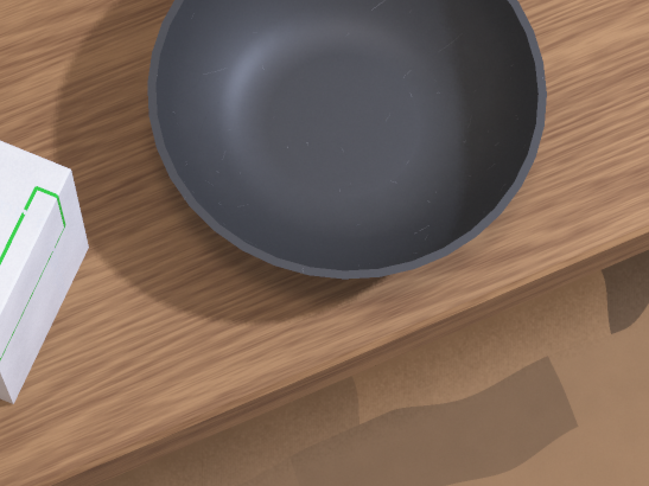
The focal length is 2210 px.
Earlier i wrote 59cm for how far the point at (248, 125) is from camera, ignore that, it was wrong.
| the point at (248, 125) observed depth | 81cm |
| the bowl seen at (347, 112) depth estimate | 81cm |
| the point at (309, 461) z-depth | 153cm |
